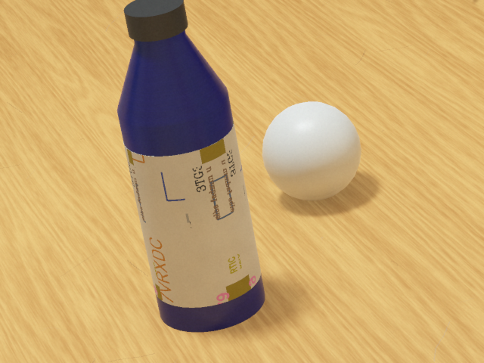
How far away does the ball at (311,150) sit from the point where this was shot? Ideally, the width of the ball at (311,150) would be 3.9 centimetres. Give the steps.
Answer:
Actual span ≈ 5.5 cm
Edges: (266, 133), (356, 169)
Span in pixels = √((356 − 266)² + (169 − 133)²) = 97 px
Focal length ≈ 1940 px
Depth = focal length × actual span / span in pixels = 1940 × 5.5 / 97 = 110.0 cm
